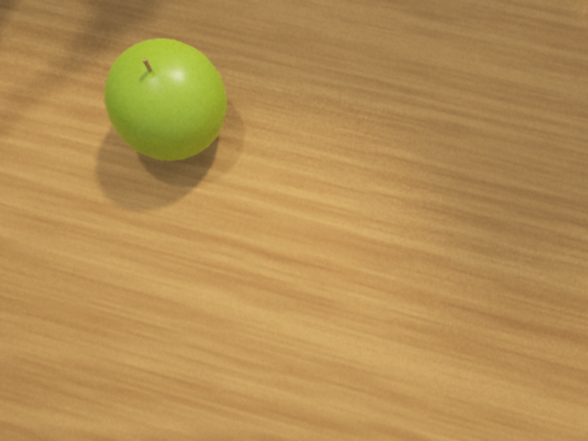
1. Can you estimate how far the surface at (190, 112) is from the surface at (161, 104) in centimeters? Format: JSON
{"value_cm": 1.7}
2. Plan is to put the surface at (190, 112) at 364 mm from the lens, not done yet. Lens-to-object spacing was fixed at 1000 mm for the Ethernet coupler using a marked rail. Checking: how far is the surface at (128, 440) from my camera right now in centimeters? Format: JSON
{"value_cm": 26.1}
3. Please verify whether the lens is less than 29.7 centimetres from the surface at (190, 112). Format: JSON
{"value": true}
